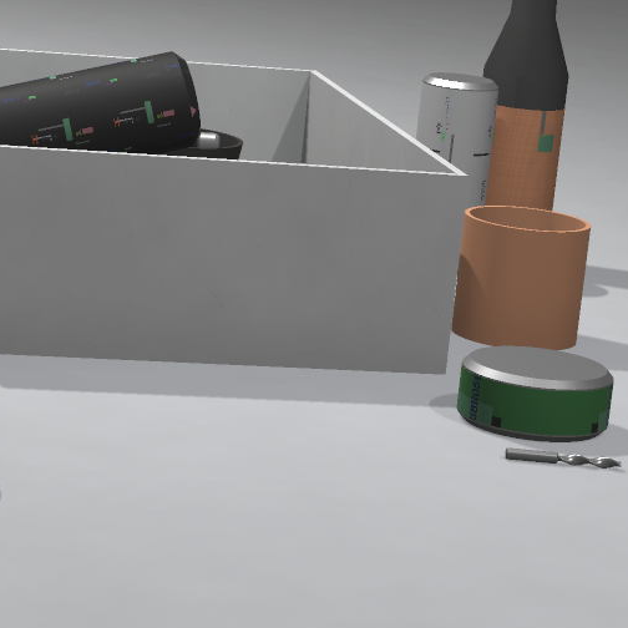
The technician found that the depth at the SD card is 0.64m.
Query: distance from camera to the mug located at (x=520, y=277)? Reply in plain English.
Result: Around 1.81m.
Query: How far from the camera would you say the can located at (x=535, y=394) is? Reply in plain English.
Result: Its depth is about 1.6m.
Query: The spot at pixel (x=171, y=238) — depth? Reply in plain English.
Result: 1.68m, roughly.
